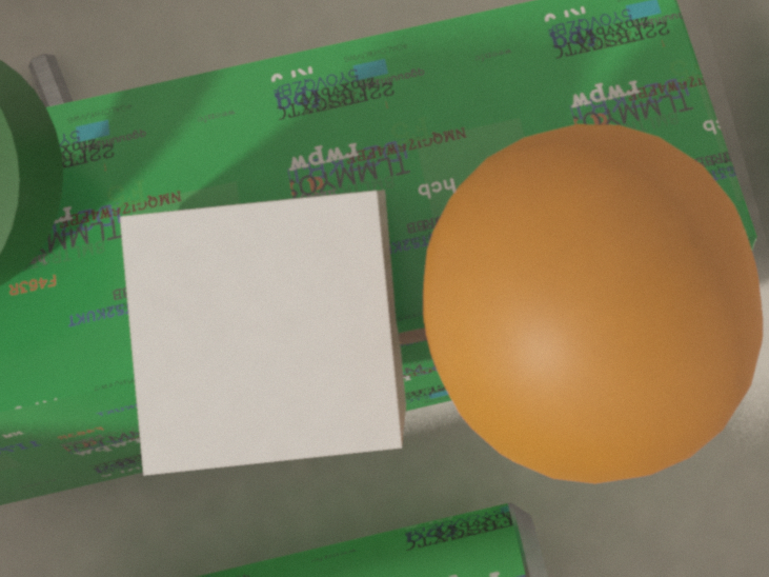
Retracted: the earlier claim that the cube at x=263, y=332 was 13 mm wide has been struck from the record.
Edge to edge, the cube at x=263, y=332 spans 51 mm.
